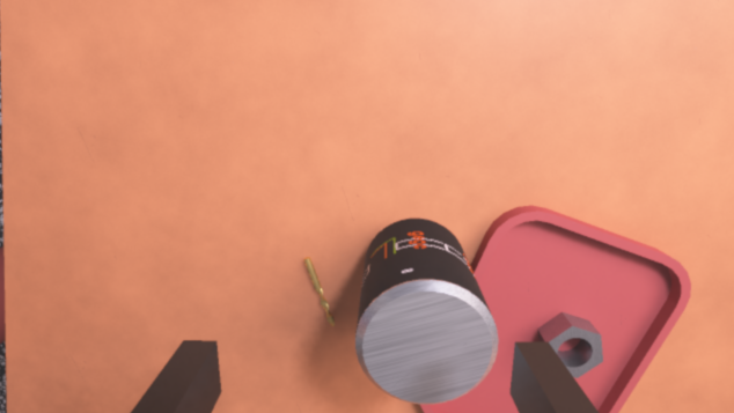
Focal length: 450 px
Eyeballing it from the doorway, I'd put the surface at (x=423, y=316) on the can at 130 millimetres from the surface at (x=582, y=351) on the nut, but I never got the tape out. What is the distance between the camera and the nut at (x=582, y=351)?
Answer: 334 millimetres
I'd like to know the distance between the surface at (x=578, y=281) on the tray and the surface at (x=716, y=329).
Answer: 116 millimetres
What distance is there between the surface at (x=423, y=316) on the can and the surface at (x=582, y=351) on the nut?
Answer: 182 millimetres
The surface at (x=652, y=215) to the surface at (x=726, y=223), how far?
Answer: 52 millimetres
